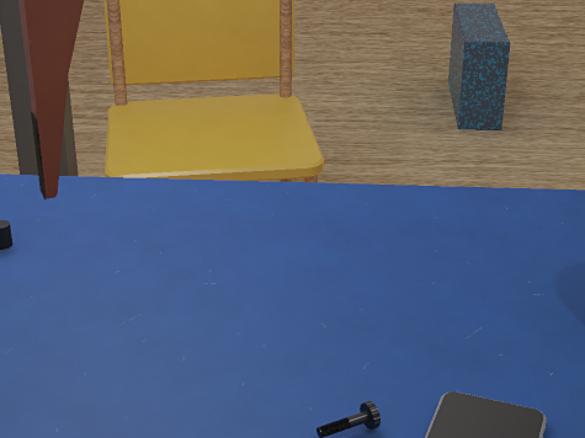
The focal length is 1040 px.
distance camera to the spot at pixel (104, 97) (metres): 3.71
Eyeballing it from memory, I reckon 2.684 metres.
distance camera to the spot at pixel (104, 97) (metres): 3.71
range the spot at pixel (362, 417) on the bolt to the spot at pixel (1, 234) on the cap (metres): 0.409
